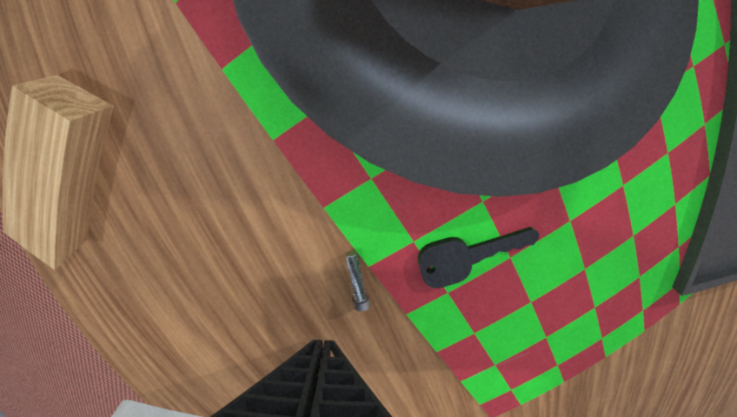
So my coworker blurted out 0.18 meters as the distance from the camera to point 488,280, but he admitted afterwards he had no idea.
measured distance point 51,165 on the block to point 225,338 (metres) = 0.118
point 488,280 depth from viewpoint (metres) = 0.16
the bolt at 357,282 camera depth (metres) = 0.15
